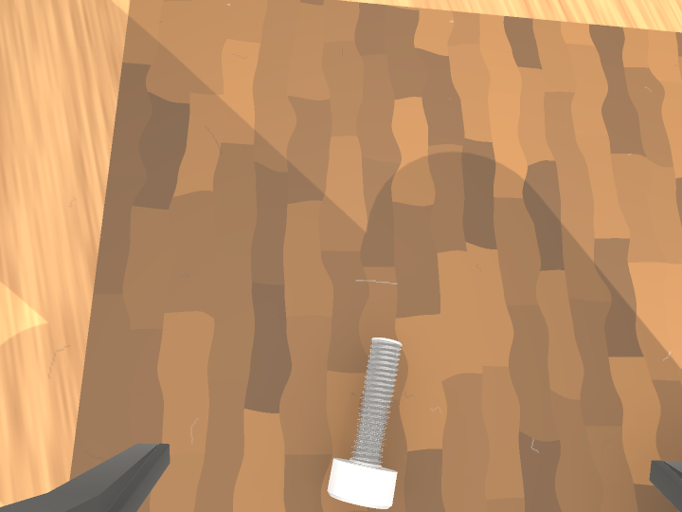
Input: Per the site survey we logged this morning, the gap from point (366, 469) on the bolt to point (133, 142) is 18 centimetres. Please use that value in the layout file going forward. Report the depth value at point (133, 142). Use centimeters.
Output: about 25.3 centimetres
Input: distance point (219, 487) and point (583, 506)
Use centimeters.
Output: about 15.8 centimetres
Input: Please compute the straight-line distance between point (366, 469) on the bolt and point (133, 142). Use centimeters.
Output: 18 centimetres
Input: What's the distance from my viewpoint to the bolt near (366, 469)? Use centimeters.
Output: about 20.2 centimetres
